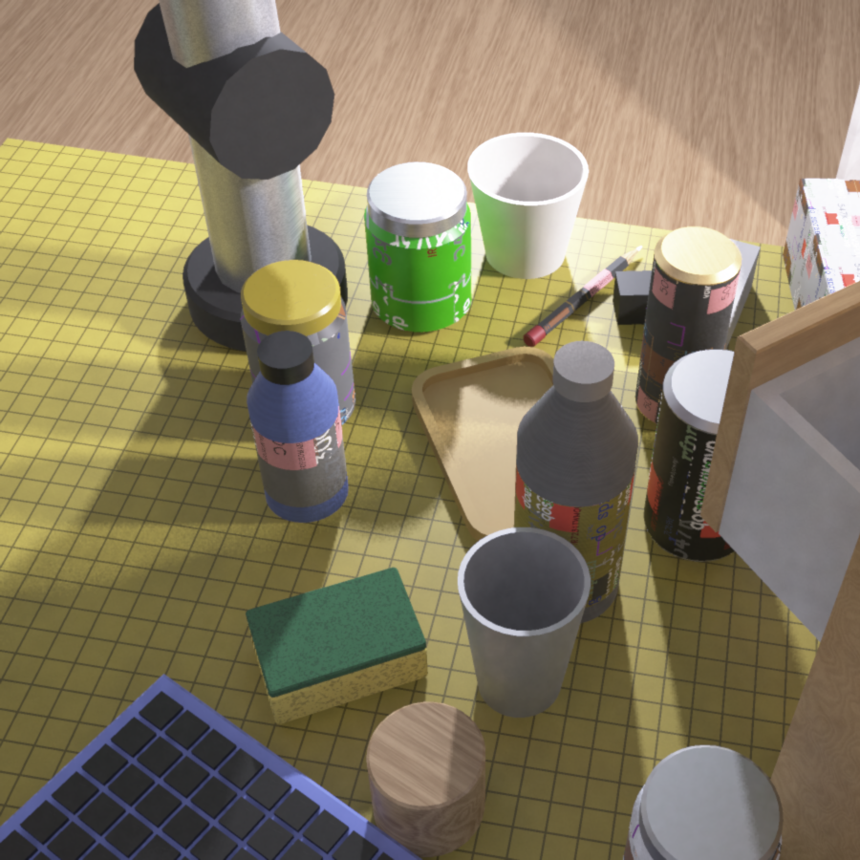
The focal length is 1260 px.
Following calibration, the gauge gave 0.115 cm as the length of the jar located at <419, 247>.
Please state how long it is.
About 0.115 metres, going by the photo. Is 0.115 cm a typo?

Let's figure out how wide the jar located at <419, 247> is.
0.069 metres

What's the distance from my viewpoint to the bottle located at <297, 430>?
0.708 metres

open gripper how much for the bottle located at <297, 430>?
0.049 metres

